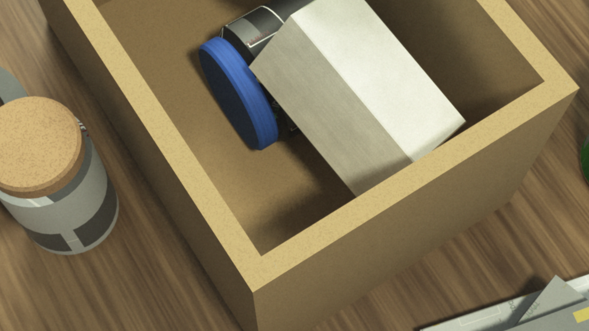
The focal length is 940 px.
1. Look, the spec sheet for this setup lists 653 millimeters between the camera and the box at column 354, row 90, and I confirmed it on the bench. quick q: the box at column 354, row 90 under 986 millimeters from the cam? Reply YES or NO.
YES
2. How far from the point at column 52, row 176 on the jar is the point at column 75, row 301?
I get 160 millimeters.
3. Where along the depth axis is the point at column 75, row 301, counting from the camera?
787 millimeters from the camera.
